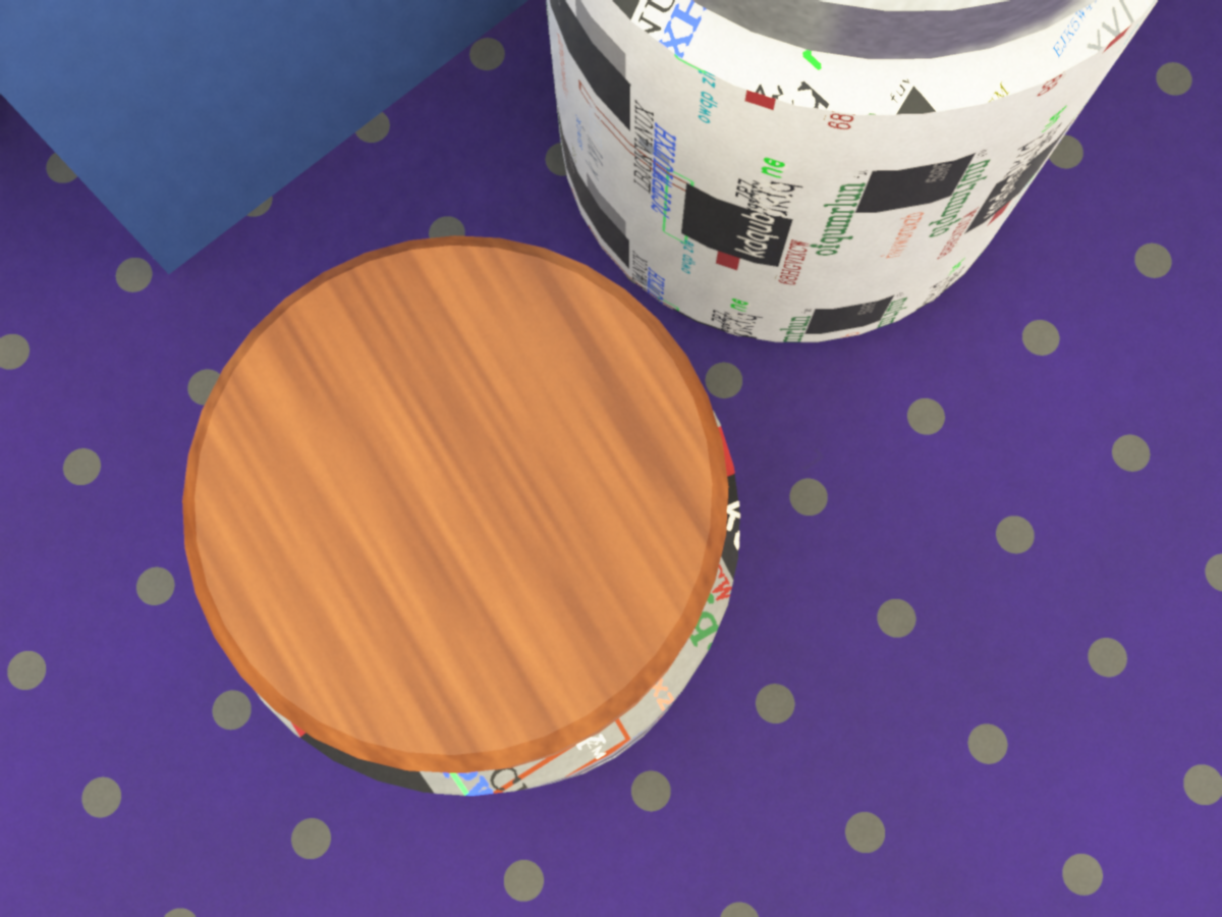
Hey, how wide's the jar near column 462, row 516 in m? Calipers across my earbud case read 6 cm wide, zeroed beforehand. Approx. 0.069 m
